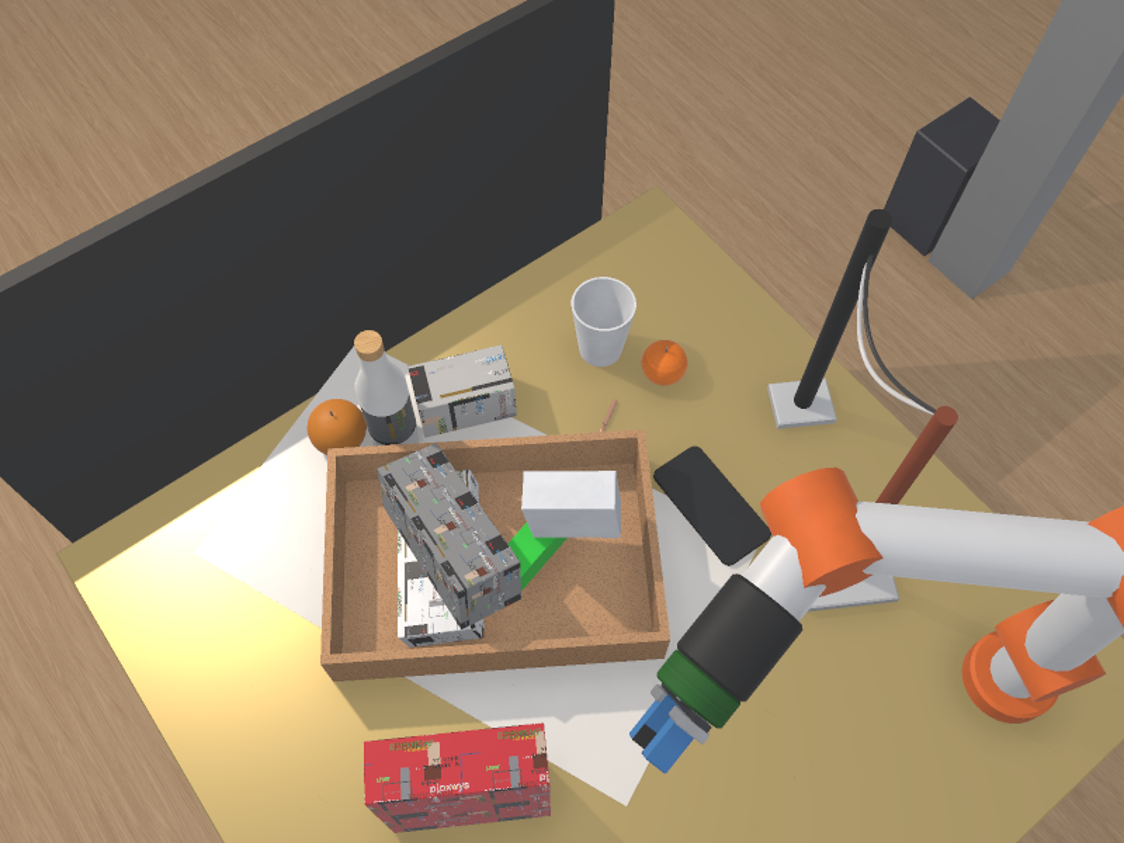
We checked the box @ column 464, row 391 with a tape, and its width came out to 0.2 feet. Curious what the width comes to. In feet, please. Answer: 0.2
